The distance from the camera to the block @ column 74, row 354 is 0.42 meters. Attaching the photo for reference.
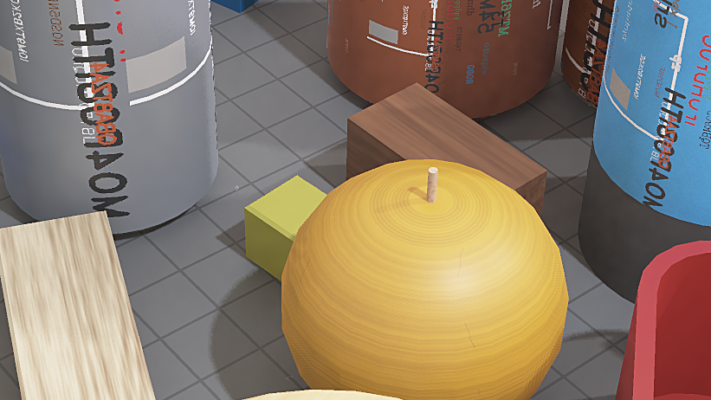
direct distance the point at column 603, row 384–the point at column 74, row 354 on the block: 0.157 meters
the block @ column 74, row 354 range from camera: 0.42 meters
